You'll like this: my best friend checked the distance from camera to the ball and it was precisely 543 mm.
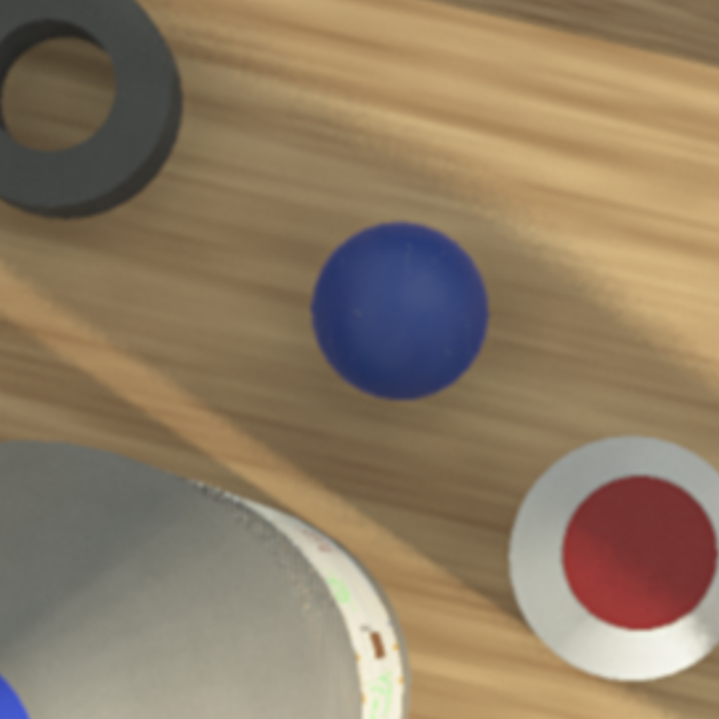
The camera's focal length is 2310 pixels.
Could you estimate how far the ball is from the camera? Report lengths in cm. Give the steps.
Distance: about 54.3 cm (as stated)
No estimate is needed, so the answer is 54.3 cm.
